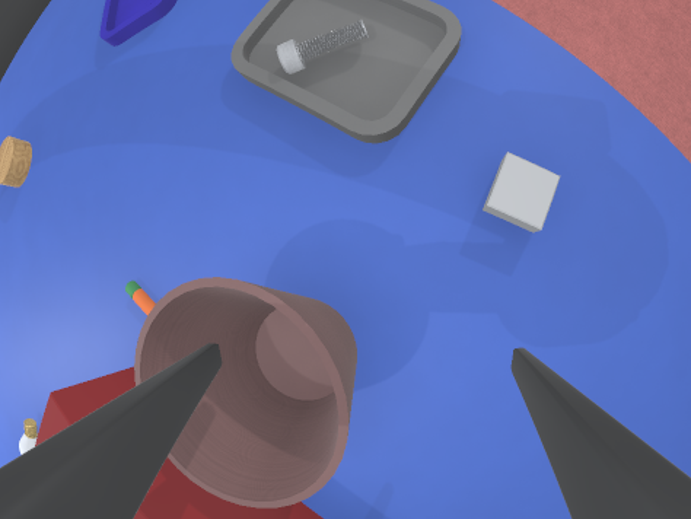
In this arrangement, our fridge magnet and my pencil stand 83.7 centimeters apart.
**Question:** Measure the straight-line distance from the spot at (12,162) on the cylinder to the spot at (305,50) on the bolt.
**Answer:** roughly 29 centimeters

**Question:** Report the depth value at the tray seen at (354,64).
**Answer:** 18.5 centimeters from the camera.

